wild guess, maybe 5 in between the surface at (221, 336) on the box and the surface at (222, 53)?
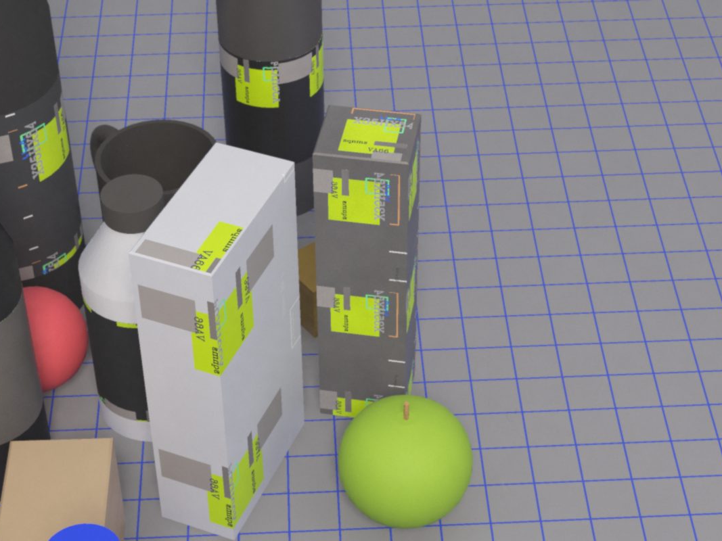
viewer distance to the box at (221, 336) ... 29 in
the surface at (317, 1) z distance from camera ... 37 in
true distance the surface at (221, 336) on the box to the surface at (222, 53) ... 10 in
